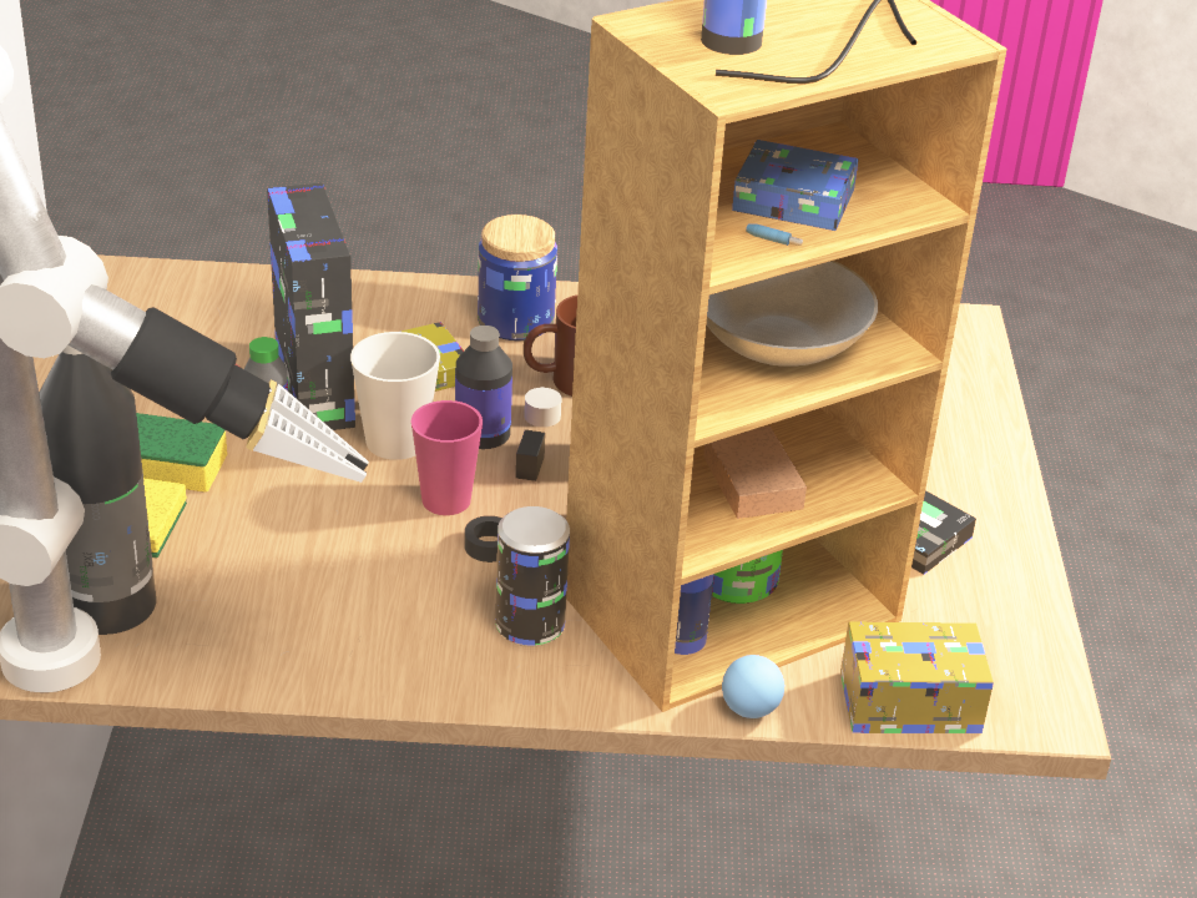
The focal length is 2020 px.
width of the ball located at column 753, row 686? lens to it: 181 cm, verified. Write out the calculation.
Distance from the camera = 181.0 cm (given)
Endpoints: (722, 686), (783, 686)
Size in the image = 783 - 722 = 61 px
True size = distance from the camera * size in the image / focal length = 181.0 * 61 / 2020 = 5.5 cm
